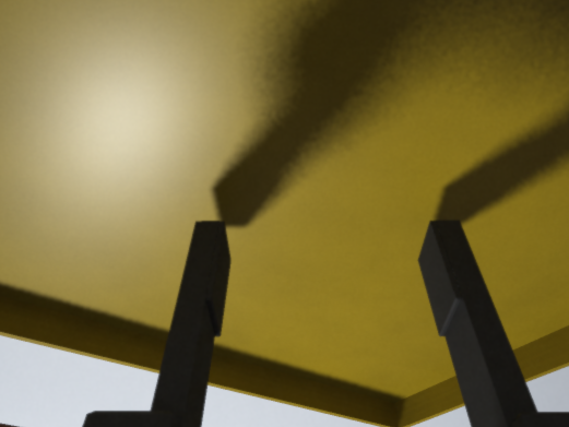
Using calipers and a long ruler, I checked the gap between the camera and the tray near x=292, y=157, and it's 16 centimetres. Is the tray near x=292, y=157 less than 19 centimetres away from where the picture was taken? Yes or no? Yes.
